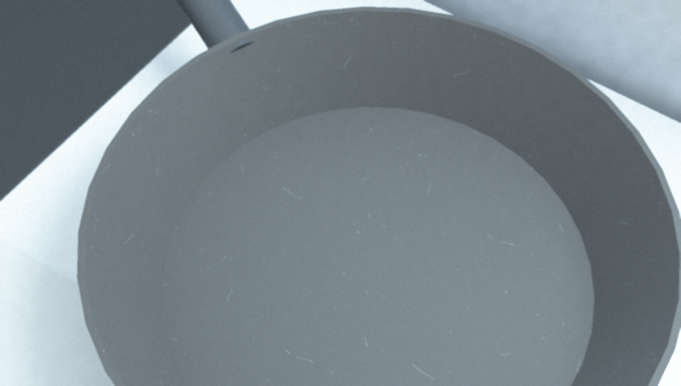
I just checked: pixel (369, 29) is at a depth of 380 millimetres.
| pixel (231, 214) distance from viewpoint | 364 millimetres |
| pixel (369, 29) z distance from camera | 380 millimetres |
